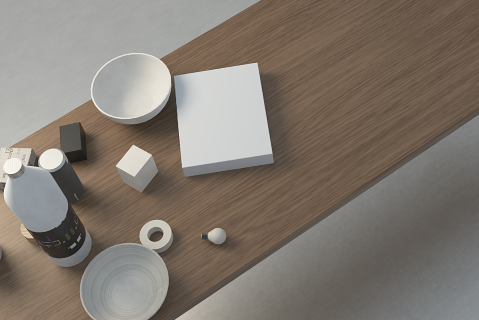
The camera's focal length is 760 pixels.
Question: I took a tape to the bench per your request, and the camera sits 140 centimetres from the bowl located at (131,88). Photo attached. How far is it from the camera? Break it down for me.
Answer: Depth ≈ 140.0 cm (as stated)
There's nothing to calculate: the depth is 140.0 cm.
